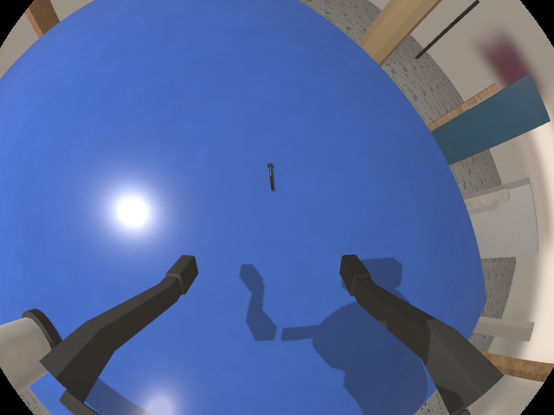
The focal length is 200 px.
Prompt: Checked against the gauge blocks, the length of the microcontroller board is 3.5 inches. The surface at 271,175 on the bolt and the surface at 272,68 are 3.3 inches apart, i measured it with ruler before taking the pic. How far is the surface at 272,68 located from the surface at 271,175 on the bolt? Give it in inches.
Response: 3.3

